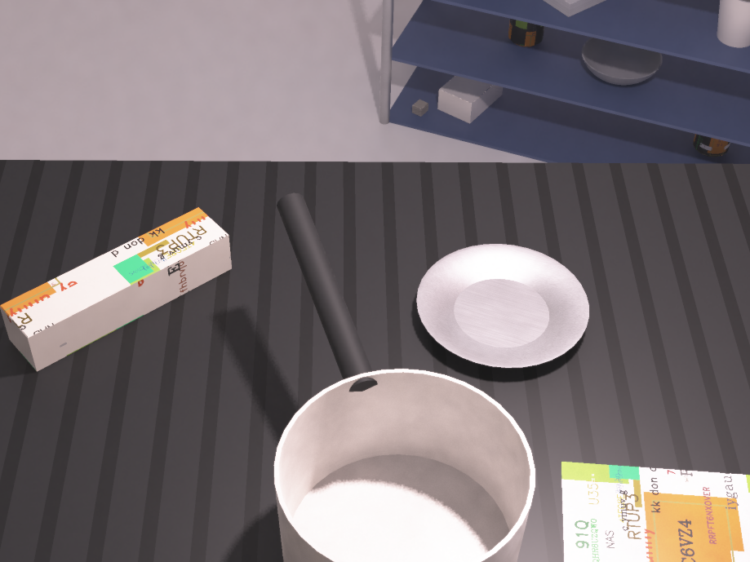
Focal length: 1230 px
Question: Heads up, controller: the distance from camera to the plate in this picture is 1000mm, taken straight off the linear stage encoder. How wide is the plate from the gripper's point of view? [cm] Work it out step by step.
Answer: Distance ≈ 100.0 cm (your figure)
Opposite edges: (417, 305), (588, 305)
Size in the image = 588 - 417 = 171 px
True size = distance * size in the image / focal length = 100.0 * 171 / 1230 = 13.9 cm
